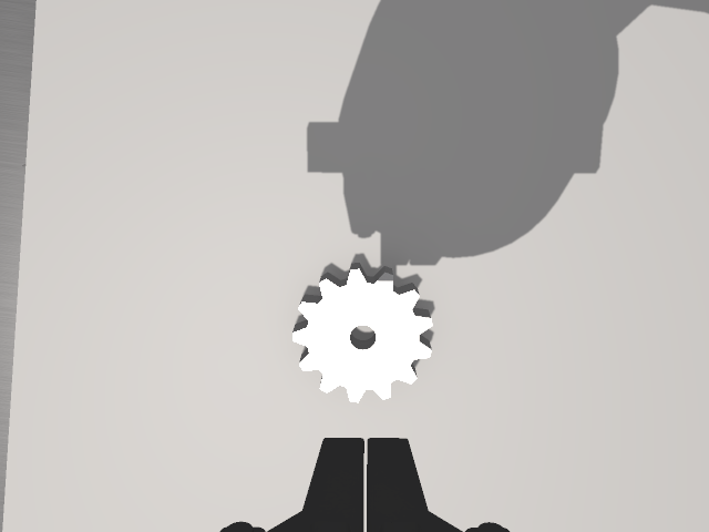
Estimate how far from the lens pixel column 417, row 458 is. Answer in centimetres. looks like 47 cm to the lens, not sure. approximately 24 cm
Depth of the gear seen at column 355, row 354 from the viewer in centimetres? approximately 22 cm
